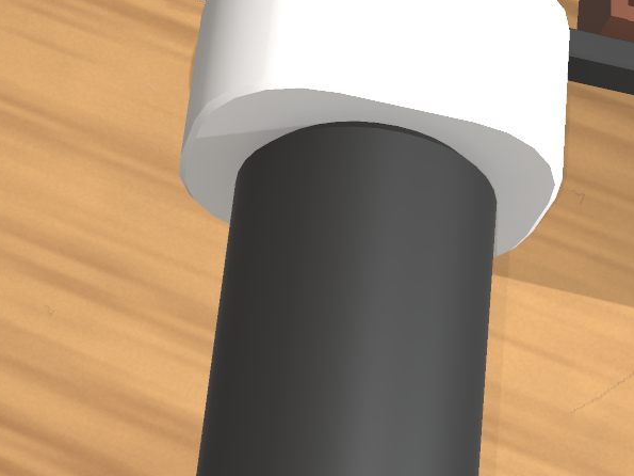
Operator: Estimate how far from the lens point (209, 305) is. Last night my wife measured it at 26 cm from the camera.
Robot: 26 cm
